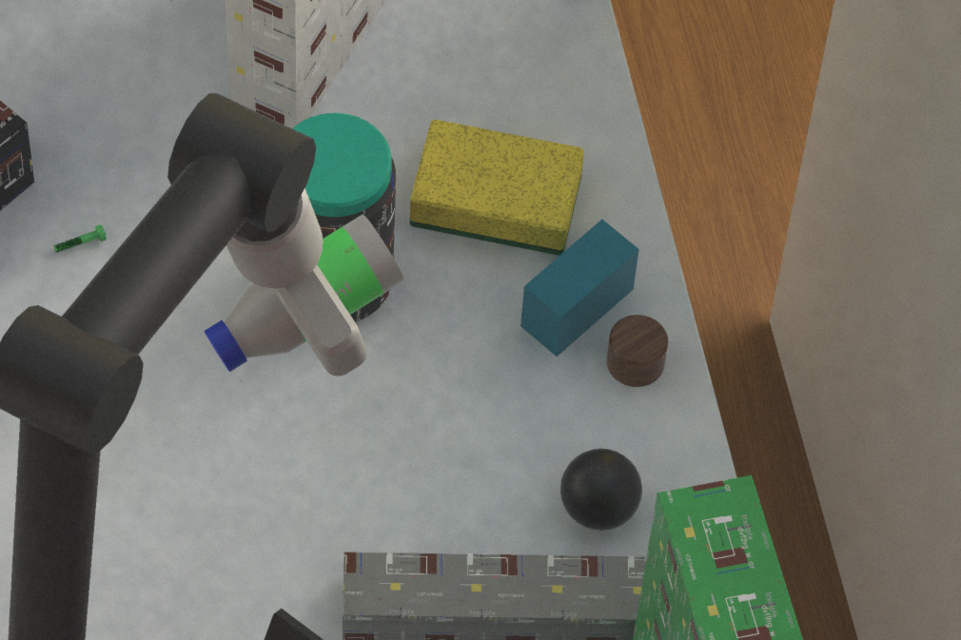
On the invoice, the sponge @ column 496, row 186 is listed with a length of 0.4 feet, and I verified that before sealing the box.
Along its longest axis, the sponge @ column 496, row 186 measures 0.4 feet.
